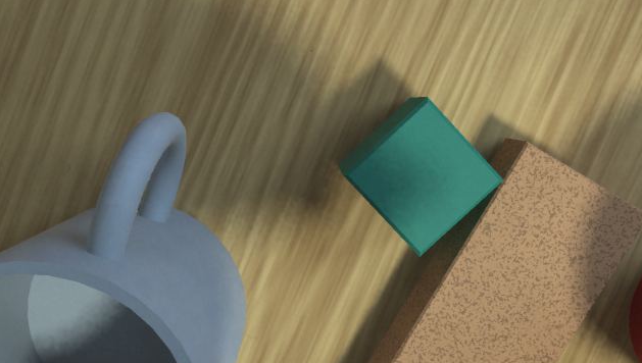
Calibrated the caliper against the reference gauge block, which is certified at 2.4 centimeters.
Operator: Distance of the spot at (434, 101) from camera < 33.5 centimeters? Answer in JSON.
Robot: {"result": true}
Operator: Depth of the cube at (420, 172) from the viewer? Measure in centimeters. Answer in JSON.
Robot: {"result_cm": 19.7}
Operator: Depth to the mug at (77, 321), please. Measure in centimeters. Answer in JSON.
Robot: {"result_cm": 23.3}
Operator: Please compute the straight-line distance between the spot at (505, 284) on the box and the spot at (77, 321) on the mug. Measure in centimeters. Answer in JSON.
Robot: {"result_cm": 15.4}
